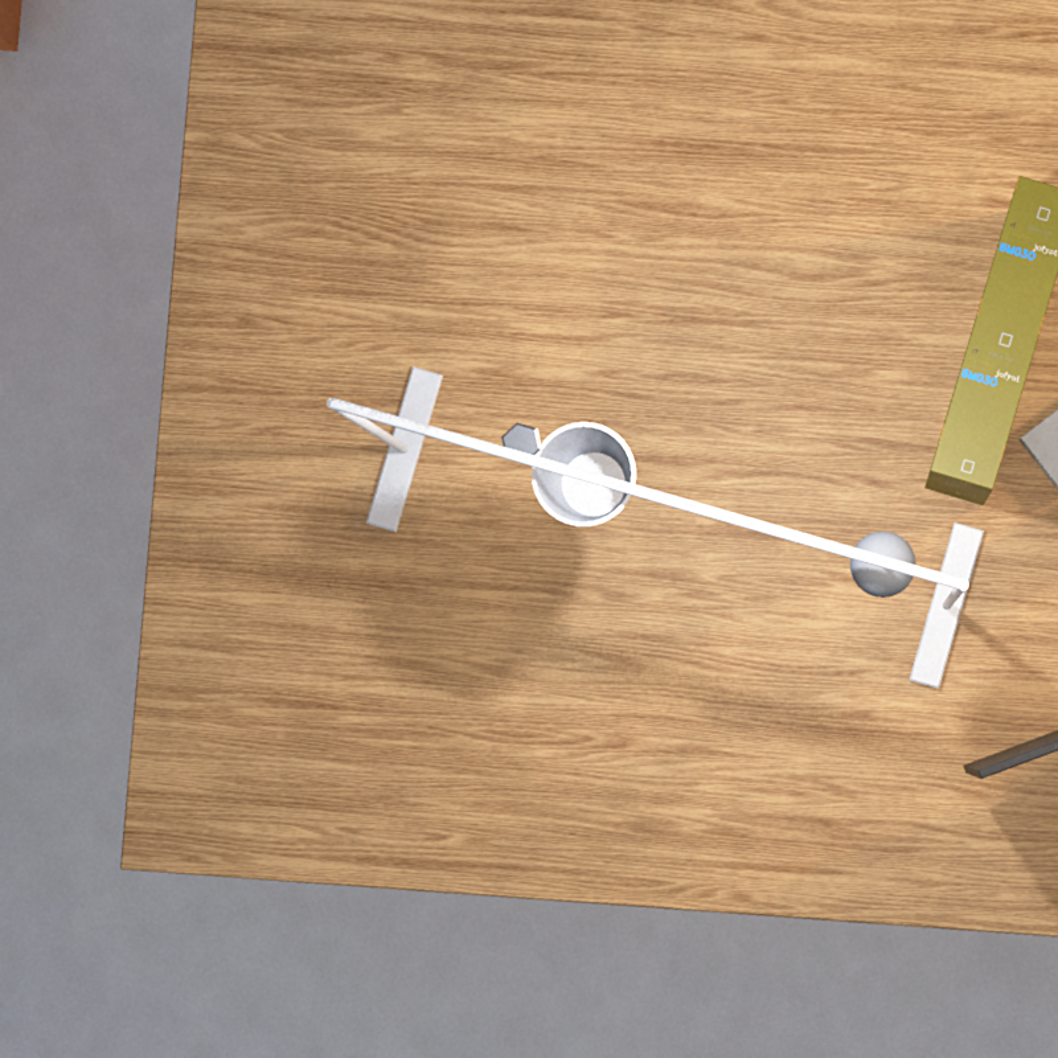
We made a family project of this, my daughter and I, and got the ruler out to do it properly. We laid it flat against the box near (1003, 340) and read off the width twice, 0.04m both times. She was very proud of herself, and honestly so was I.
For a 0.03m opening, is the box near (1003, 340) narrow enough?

No

